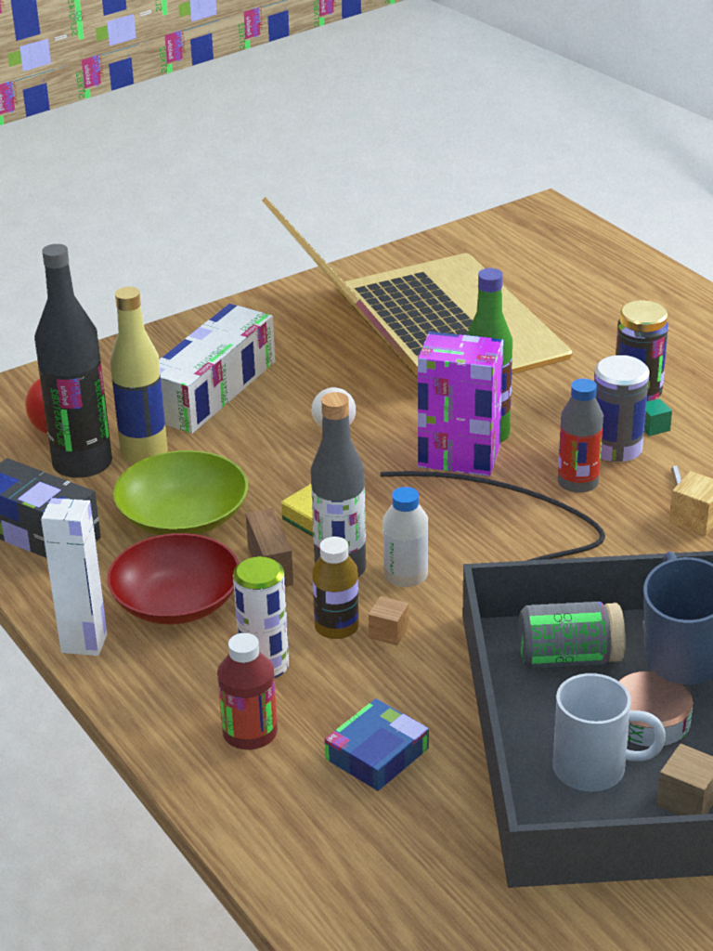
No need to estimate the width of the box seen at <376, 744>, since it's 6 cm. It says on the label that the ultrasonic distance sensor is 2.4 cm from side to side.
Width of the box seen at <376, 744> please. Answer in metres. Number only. 0.06
